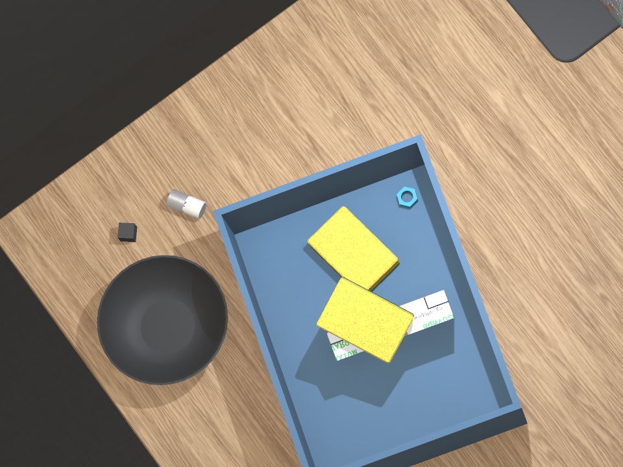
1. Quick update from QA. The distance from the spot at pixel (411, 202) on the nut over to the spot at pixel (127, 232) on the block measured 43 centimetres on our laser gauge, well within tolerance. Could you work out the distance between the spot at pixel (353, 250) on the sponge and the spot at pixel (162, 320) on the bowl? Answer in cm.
31
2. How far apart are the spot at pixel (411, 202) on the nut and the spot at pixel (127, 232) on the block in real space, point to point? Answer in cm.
43
